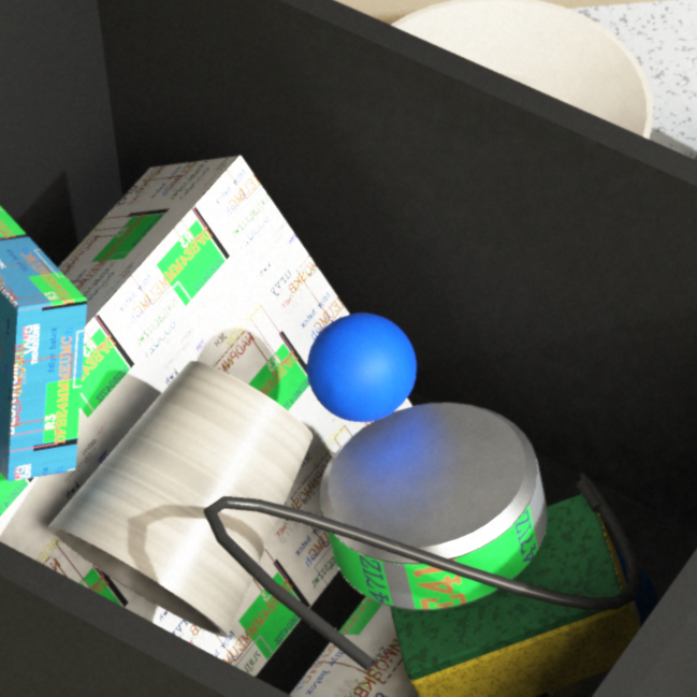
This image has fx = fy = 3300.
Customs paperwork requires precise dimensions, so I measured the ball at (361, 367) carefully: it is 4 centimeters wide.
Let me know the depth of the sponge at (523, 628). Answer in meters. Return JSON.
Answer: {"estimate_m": 1.19}
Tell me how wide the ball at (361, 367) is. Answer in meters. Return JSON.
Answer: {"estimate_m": 0.04}
